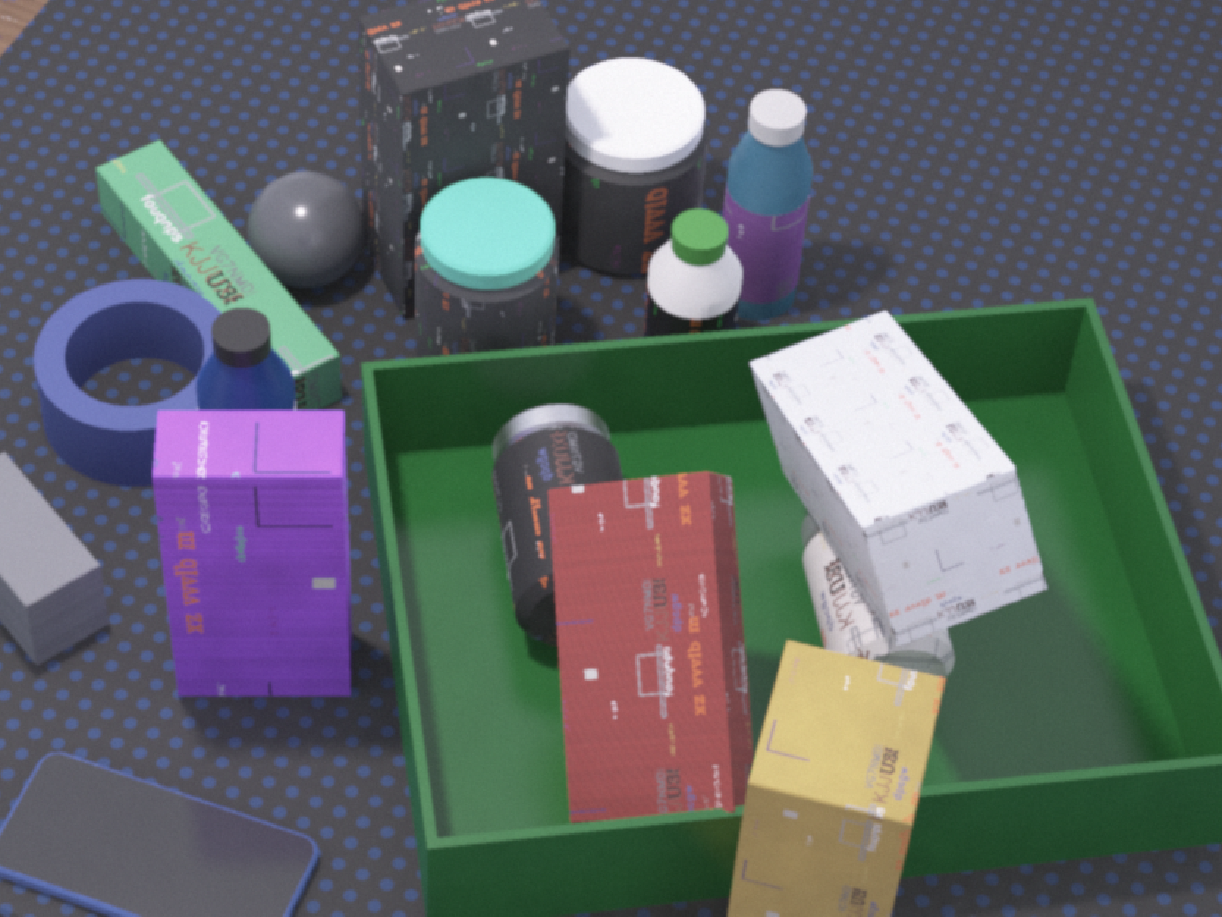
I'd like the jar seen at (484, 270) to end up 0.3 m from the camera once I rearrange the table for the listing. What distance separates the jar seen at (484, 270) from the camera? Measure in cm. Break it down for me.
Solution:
Actual size: about 7.7 cm
Endpoints: (415, 268), (558, 268)
Apparent size = 558 - 415 = 143 px
Focal length: about 2900 px
Distance = focal length * actual size / apparent size = 2900 * 7.7 / 143 = 156.2 cm
